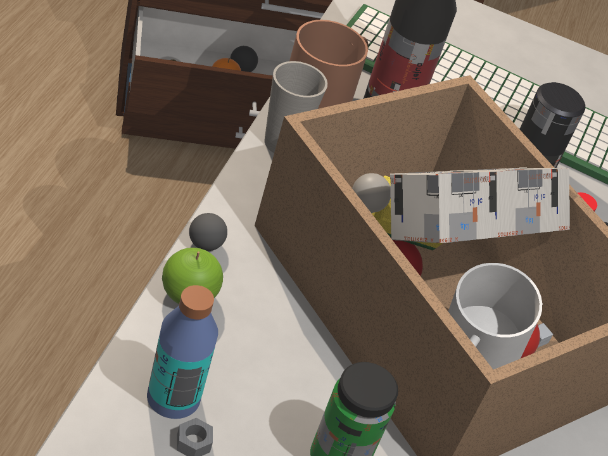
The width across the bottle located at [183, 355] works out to 2.1 inches.
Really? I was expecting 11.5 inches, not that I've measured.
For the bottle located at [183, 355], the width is 2.1 inches.
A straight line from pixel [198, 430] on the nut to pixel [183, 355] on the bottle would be 3.9 inches long.
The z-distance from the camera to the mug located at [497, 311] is 51.8 inches.
